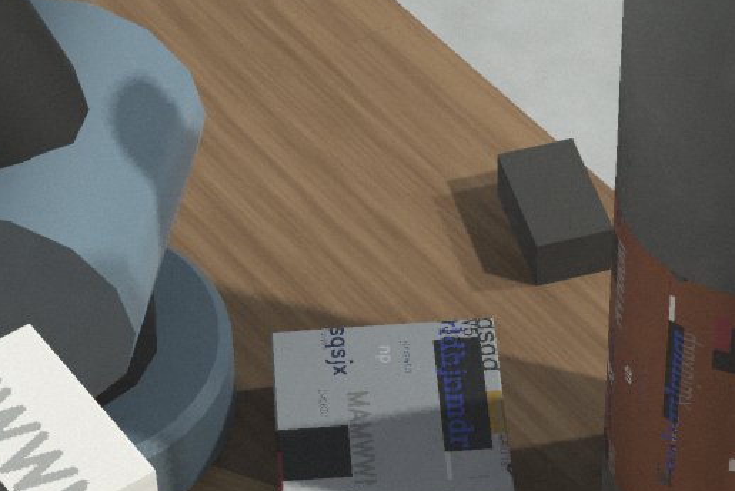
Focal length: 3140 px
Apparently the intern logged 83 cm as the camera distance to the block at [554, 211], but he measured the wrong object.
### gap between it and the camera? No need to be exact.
About 108 cm from the camera.

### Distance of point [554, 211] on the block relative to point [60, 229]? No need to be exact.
My estimate is 22 cm.

